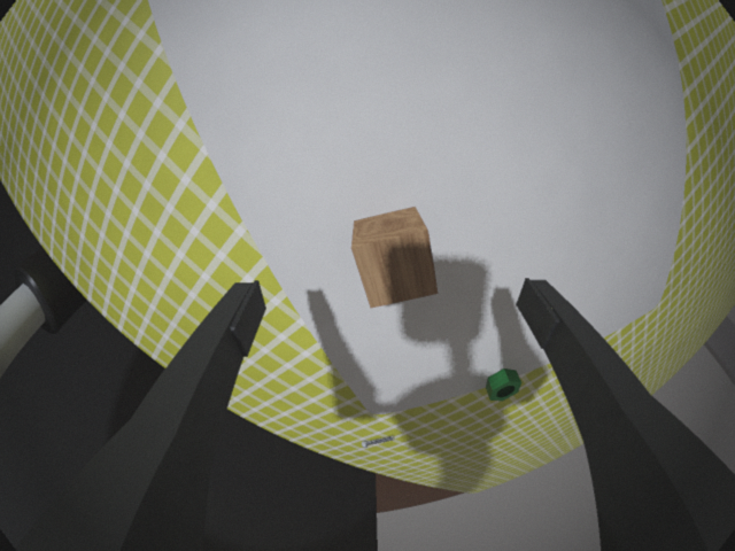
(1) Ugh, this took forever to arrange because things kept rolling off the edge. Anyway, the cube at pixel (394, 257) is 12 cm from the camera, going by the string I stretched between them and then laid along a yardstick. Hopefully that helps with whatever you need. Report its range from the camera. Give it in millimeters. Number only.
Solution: 120
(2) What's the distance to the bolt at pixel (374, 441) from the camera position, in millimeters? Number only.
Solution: 275
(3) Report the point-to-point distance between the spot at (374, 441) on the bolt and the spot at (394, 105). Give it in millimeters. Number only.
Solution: 312
